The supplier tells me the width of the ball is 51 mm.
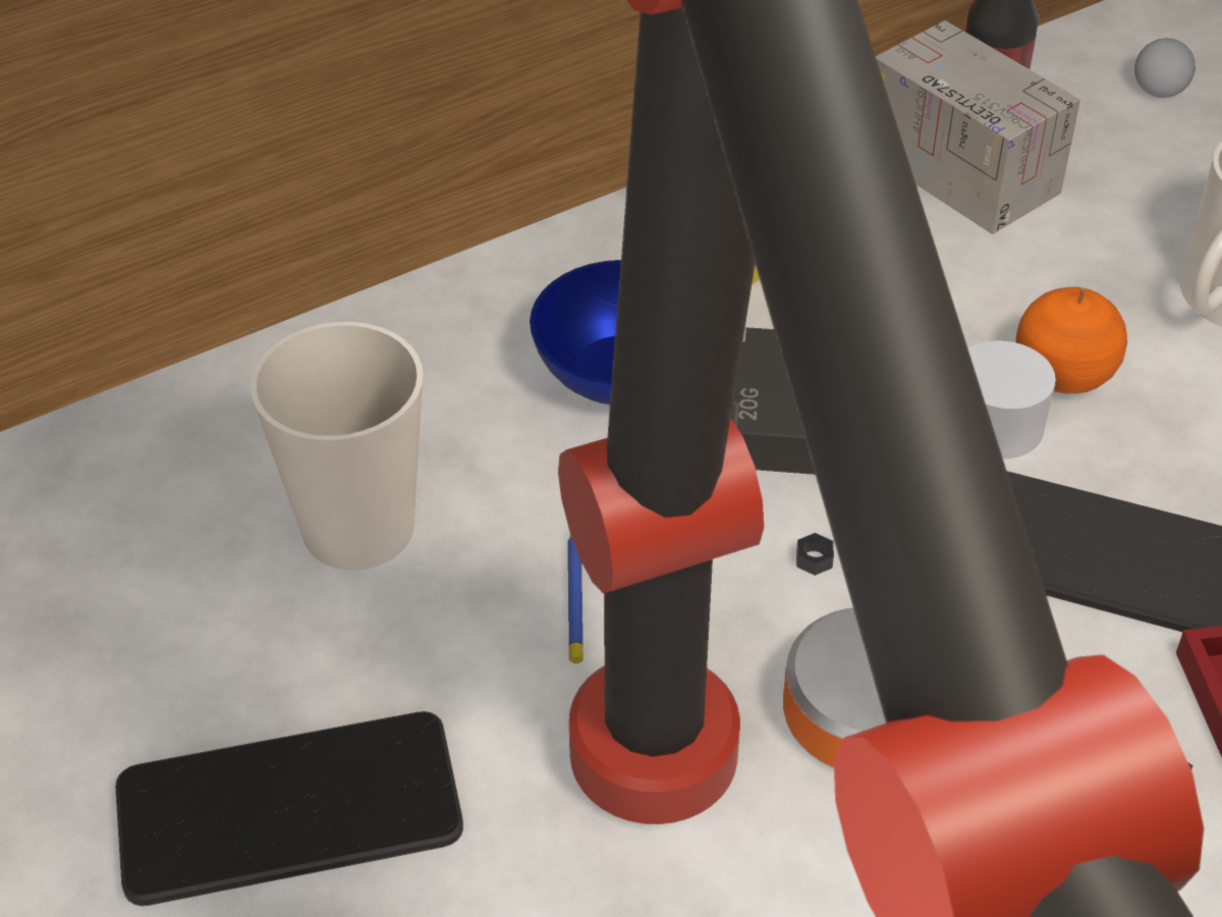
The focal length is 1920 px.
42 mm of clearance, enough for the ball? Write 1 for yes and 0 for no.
0

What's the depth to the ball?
1683 mm.

